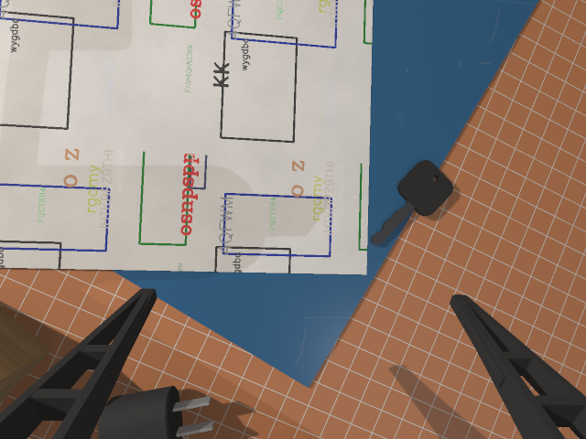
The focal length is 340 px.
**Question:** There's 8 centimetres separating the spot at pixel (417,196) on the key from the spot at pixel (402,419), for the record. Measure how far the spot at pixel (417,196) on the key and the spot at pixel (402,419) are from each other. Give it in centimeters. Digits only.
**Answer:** 8

